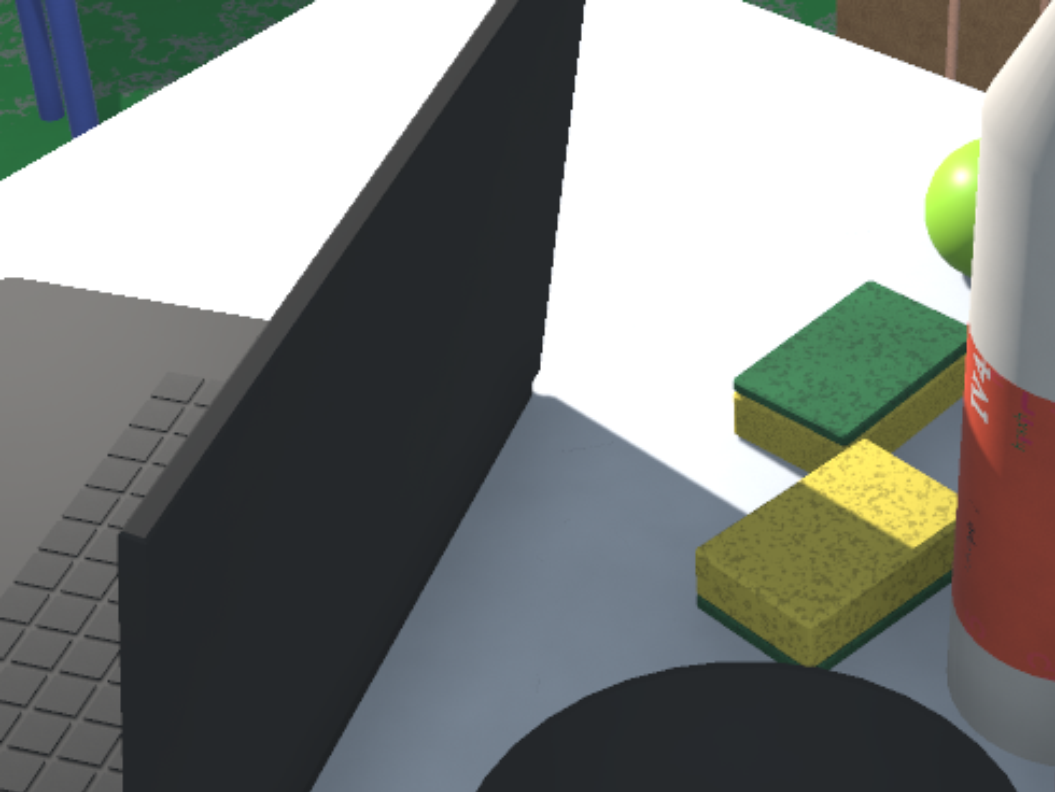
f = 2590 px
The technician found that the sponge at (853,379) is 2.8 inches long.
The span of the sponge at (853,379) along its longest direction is 2.8 inches.
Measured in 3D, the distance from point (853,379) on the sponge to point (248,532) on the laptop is 10.3 inches.
